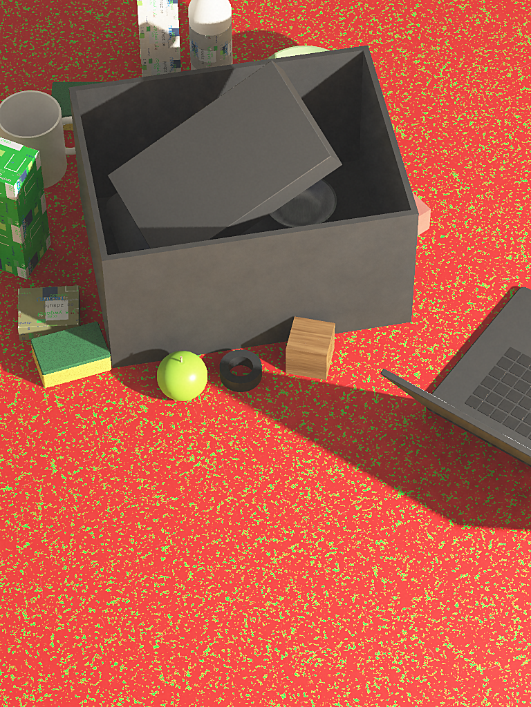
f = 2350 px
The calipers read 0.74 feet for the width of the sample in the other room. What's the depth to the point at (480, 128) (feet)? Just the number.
10.9
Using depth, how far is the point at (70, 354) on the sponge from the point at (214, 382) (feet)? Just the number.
0.6
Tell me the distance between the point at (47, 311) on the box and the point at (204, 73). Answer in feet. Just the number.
1.2
